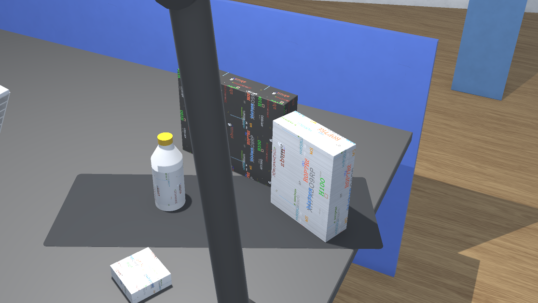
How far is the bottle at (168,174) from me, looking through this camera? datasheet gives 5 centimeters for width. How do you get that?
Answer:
Physical size: about 5.0 cm (your figure)
Endpoints: (152, 172), (183, 170)
Apparent size = sqrt((183 - 152)^2 + (172 - 170)^2) = 31 px
Focal length: about 550 px
Depth = focal length * physical size / apparent size = 550 * 5.0 / 31 = 88.7 cm
